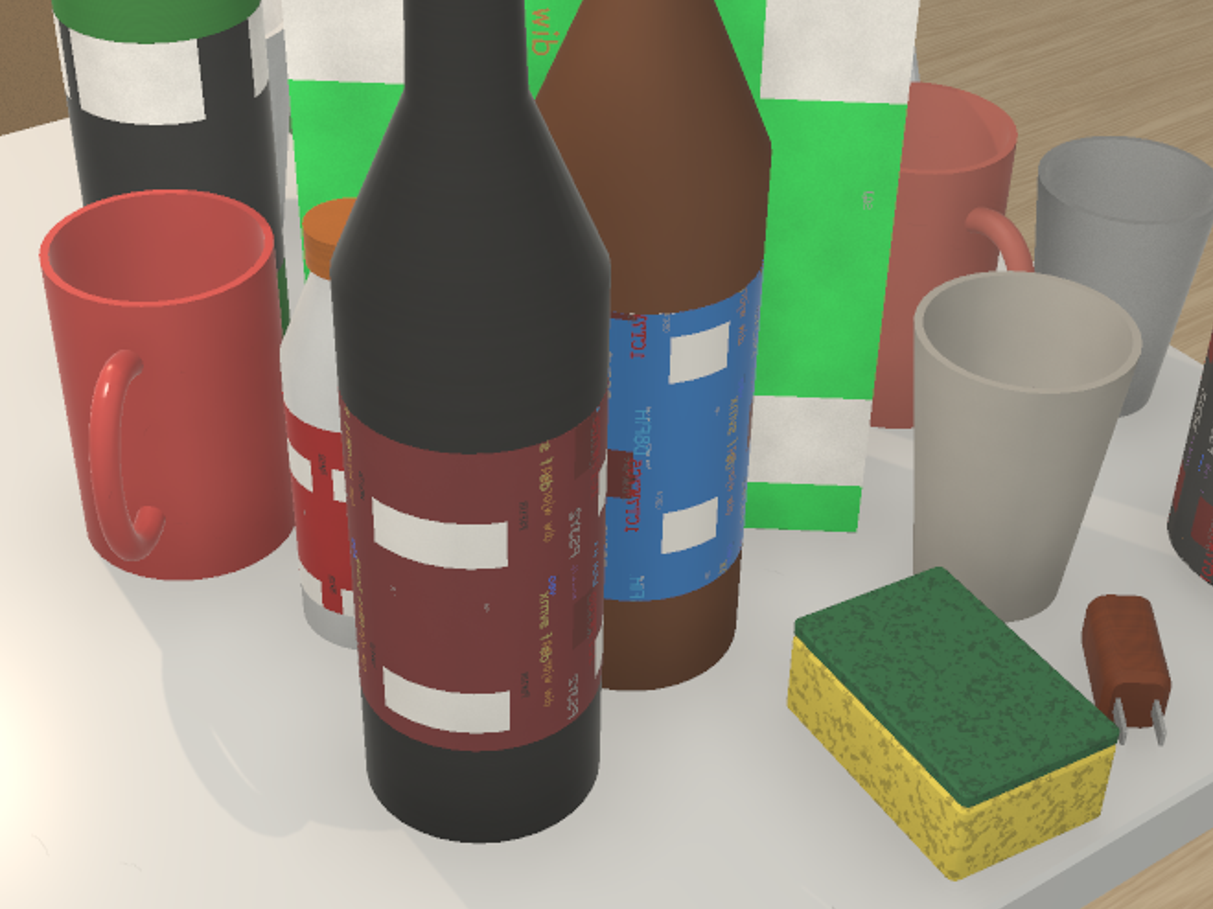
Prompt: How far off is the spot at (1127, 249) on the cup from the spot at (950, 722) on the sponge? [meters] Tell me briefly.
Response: About 0.235 m apart.

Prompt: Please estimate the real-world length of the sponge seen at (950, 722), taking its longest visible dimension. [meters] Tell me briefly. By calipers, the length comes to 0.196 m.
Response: 0.196 m end to end.

